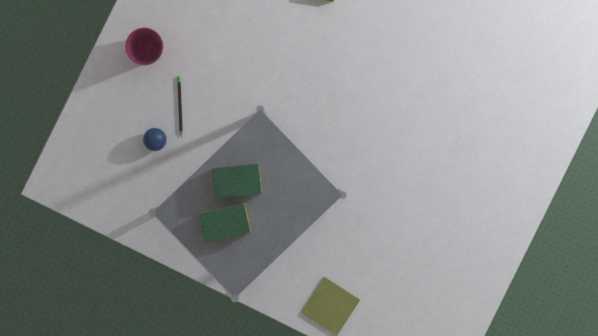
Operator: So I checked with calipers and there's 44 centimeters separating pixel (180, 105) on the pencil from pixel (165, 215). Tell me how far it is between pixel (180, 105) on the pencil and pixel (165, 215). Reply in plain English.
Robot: Straight-line distance, pixel (180, 105) on the pencil to pixel (165, 215): 44 centimeters.
